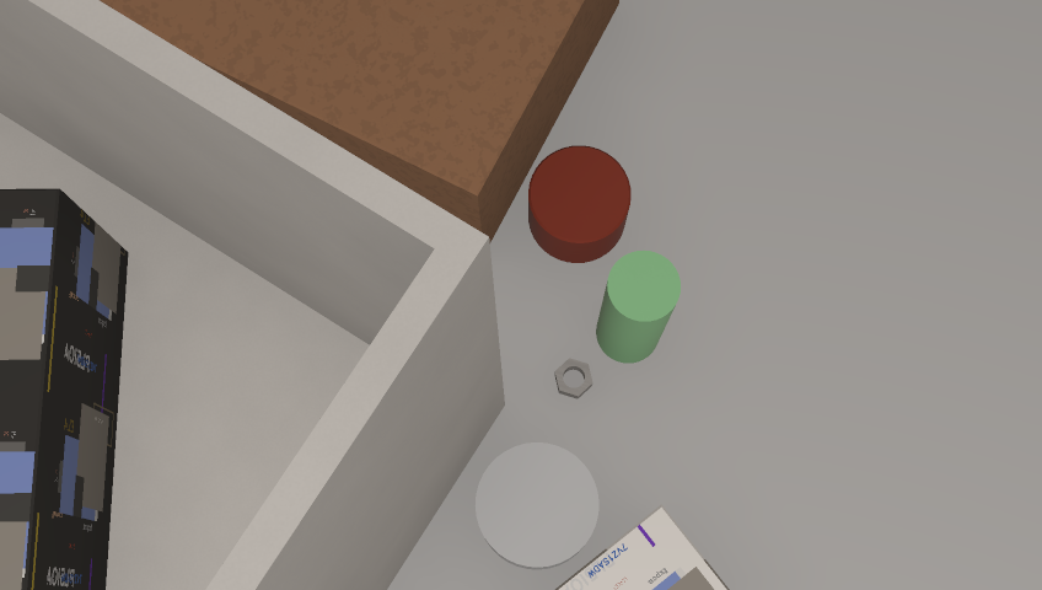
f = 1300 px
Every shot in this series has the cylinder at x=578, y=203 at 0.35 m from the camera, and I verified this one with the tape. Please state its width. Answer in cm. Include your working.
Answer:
Depth: about 35.0 cm (your figure)
Endpoints: (528, 204), (629, 204)
Apparent size = 629 - 528 = 101 px
Physical size = depth * apparent size / focal length = 35.0 * 101 / 1300 = 2.7 cm
